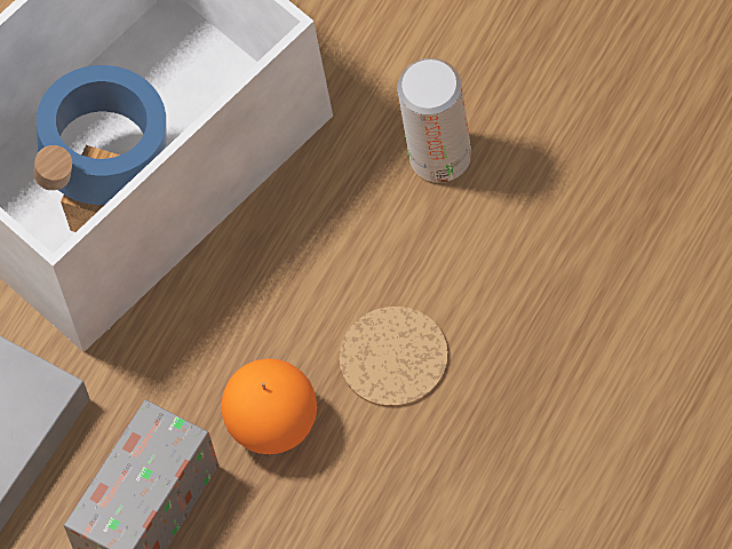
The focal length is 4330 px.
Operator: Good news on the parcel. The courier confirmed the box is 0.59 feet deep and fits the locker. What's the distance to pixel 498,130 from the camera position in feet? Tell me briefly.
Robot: Somewhere near 12.1 feet.
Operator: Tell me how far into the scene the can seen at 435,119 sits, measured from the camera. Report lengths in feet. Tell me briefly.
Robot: Roughly 11.7 feet.
